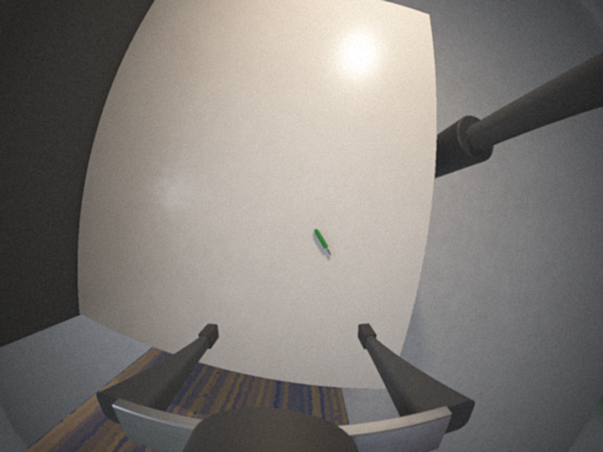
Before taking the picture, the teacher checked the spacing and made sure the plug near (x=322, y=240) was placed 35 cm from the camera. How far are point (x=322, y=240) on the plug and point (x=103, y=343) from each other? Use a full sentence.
Going straight from point (x=322, y=240) on the plug to point (x=103, y=343) covers 146 cm.
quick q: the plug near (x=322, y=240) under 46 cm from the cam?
yes
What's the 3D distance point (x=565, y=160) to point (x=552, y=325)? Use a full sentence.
The vector from point (x=565, y=160) to point (x=552, y=325) has a length of 108 cm.
